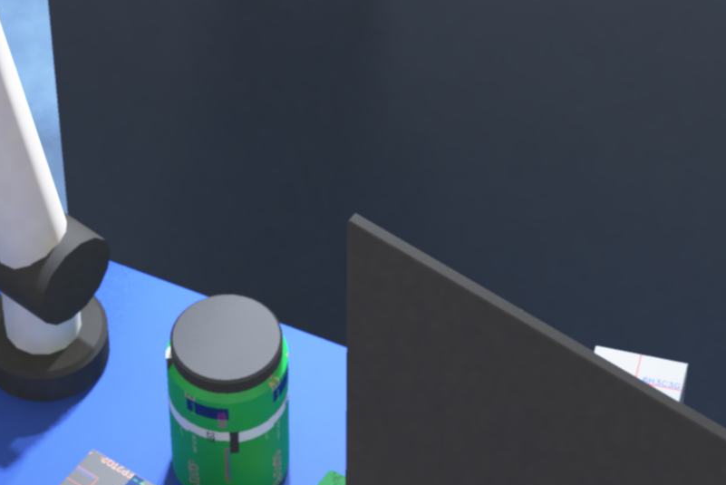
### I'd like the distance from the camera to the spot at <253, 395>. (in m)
2.26 metres

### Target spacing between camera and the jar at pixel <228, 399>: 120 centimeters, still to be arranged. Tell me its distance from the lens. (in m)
2.26 metres

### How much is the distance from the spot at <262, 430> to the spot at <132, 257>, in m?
0.79 metres

